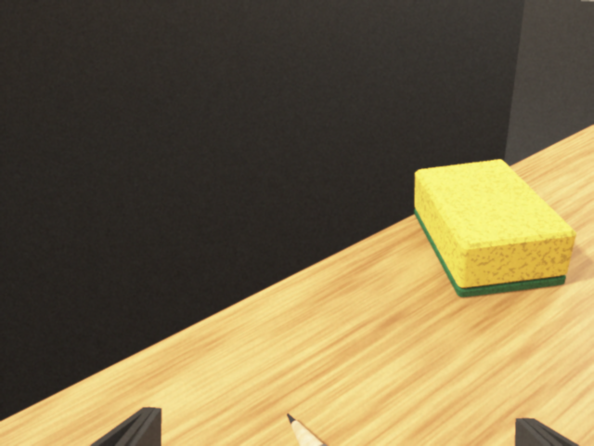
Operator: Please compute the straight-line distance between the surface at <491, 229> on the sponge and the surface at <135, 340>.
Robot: approximately 558 mm
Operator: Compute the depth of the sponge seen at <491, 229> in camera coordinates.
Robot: approximately 253 mm
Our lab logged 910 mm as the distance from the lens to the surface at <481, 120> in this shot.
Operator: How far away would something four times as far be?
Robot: 3640 mm
